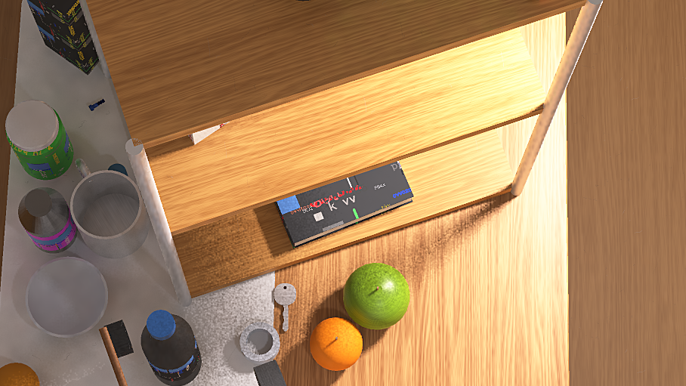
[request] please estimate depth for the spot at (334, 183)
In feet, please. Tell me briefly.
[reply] Estimated at 6.9 ft.
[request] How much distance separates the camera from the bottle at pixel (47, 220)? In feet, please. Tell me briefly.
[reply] Looks like 6.6 ft.
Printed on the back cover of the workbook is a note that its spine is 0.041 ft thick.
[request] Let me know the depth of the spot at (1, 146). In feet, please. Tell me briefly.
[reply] Approximately 10.1 ft.
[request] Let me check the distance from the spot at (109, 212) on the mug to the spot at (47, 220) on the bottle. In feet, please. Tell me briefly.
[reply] Around 0.4 ft, point to point.
